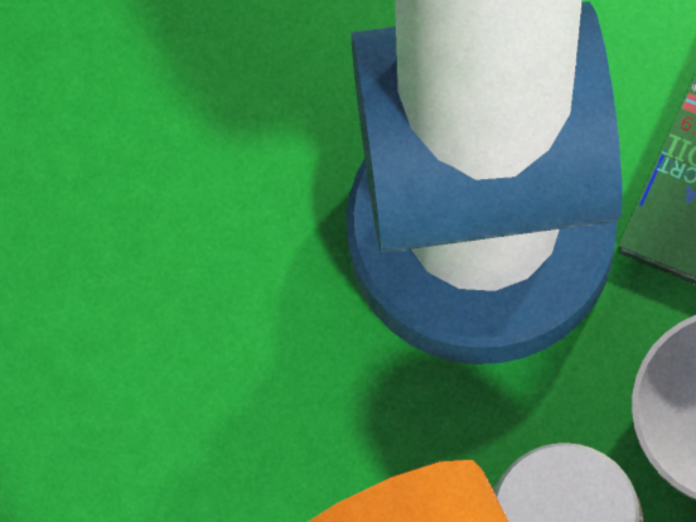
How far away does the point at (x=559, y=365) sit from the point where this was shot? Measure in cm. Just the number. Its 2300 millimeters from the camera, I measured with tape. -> 230
